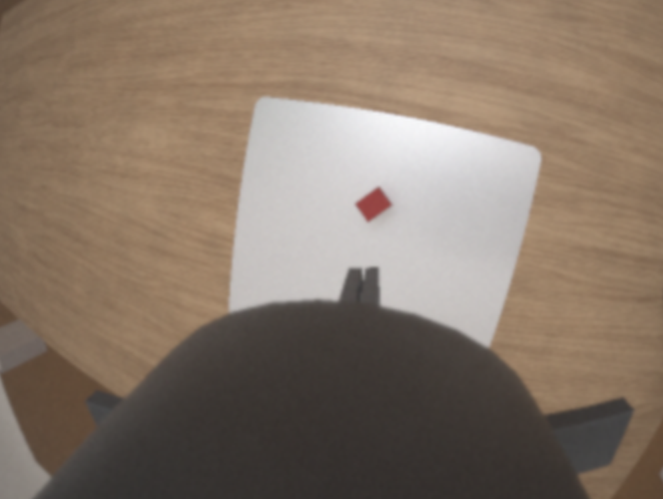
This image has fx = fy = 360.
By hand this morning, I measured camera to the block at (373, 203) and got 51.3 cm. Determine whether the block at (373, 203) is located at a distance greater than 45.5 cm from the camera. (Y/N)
Y.

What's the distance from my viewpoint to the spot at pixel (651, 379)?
About 45.2 cm.

